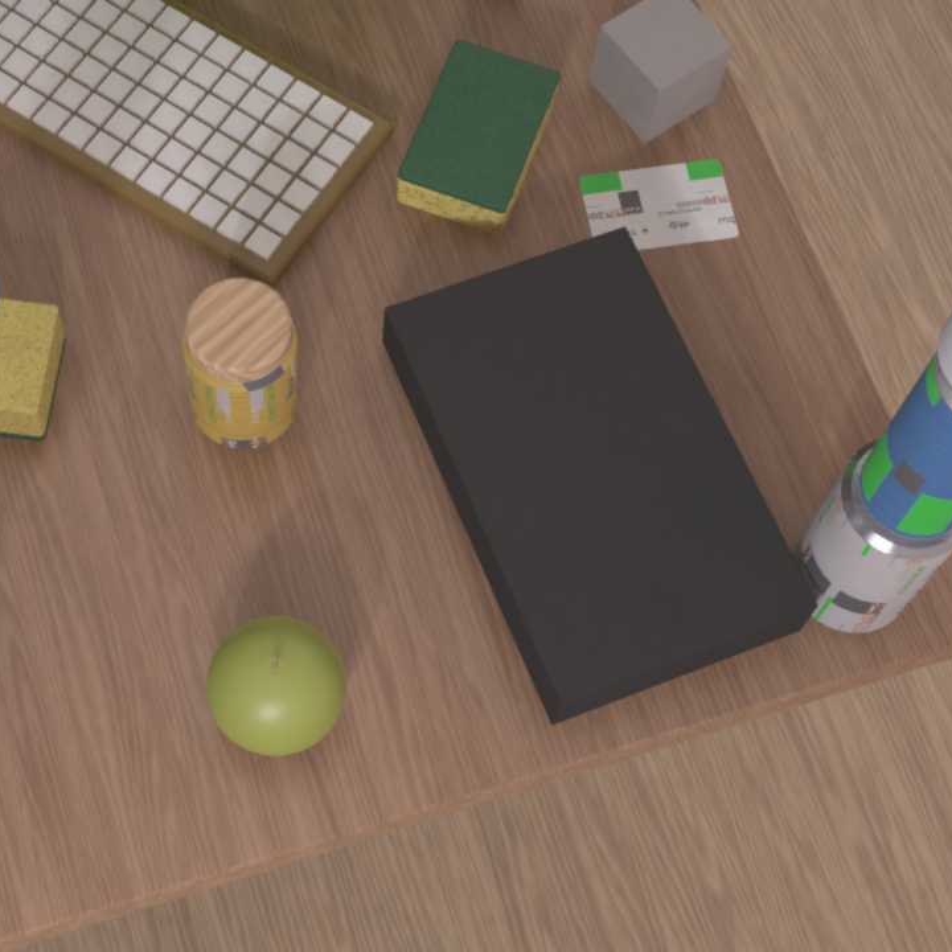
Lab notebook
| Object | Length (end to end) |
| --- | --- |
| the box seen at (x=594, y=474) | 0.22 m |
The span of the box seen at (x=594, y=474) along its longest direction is 0.22 m.
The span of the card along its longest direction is 0.076 m.
